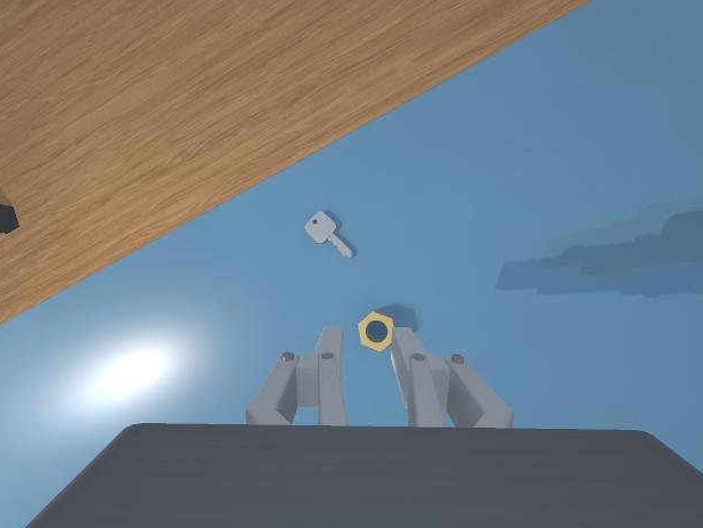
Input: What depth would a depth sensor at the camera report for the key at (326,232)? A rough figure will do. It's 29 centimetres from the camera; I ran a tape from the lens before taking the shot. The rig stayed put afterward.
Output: That's given as 29 centimetres.
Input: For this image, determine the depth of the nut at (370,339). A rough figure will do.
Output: 27 centimetres.
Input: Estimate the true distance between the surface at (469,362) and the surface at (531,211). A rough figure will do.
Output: I get 15 centimetres.
